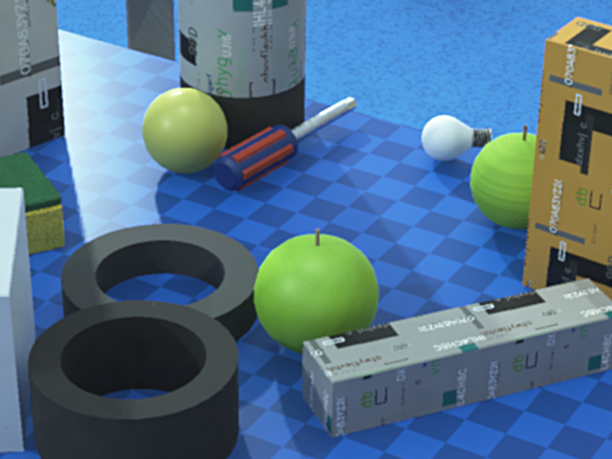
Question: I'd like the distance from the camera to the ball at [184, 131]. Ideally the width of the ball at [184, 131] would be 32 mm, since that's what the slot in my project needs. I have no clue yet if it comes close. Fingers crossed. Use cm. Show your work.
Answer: Physical span ≈ 5.5 cm
Edges: (147, 112), (222, 149)
Span in the image = √((222 - 147)² + (149 - 112)²) = 84 px
Focal length ≈ 1750 px
Distance = focal length · physical span / span in the image = 1750 · 5.5 / 84 = 114.6 cm
